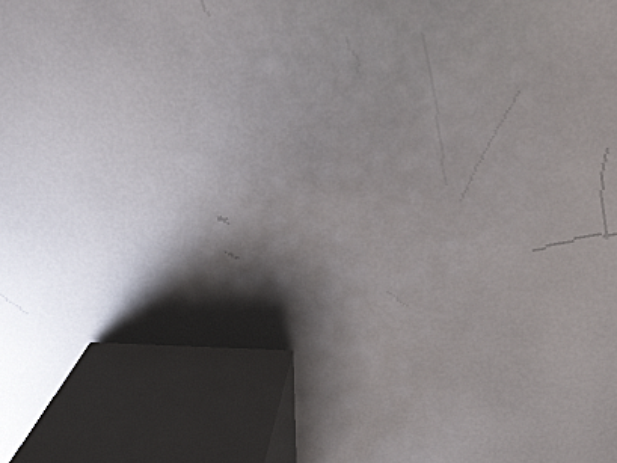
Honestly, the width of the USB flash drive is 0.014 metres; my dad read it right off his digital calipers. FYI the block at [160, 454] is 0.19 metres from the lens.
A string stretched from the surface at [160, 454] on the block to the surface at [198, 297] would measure 0.05 metres.
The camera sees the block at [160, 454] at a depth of 0.19 metres.
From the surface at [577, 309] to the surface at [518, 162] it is 0.04 metres.
